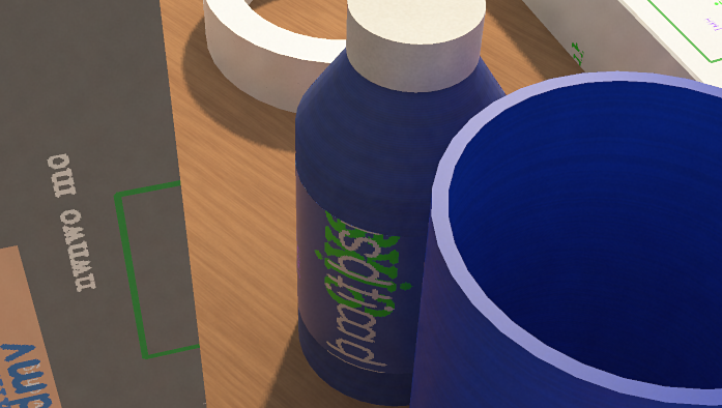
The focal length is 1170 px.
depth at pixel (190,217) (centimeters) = 36.3
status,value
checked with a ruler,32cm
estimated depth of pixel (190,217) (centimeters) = 32
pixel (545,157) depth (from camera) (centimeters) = 21.9
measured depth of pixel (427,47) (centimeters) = 21.5
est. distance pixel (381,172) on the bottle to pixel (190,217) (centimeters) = 10.6
